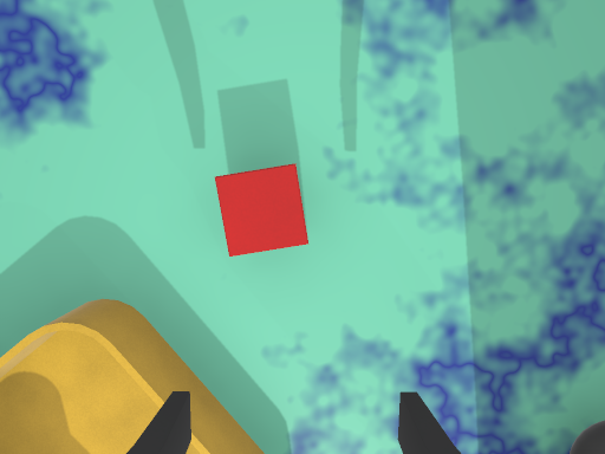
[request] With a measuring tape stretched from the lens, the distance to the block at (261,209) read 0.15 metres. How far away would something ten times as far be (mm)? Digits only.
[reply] 1500
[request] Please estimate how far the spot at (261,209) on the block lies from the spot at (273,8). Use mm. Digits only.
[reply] 94
